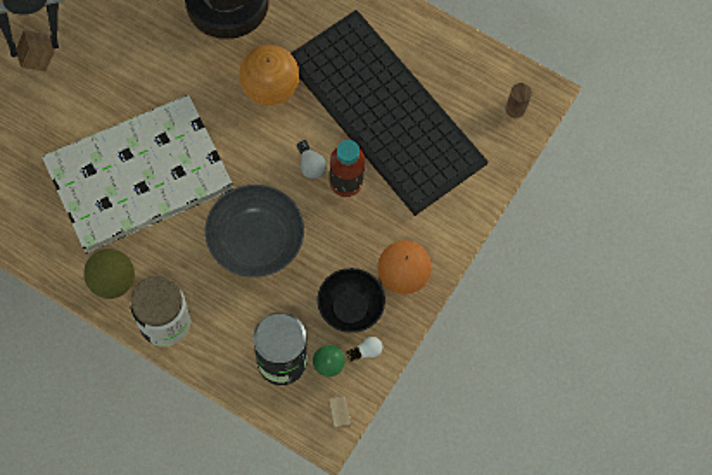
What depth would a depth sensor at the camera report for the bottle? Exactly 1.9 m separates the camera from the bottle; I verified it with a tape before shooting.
1.9 m
